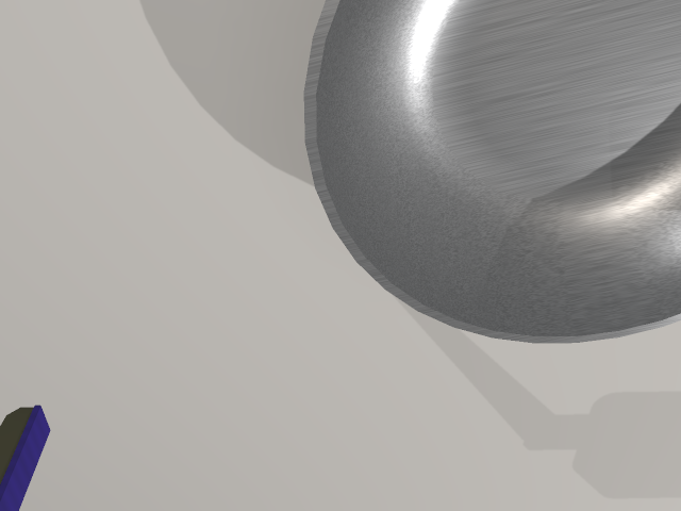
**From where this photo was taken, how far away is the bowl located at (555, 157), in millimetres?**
approximately 208 millimetres

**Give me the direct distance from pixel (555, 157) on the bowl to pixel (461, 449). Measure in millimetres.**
approximately 152 millimetres

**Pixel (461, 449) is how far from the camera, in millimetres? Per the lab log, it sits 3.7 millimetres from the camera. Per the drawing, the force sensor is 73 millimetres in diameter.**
It looks closer to 302 millimetres, so I'd double-check that 3.7 millimetres.

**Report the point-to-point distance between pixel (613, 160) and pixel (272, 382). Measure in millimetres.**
approximately 153 millimetres

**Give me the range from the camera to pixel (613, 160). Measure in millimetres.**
approximately 209 millimetres

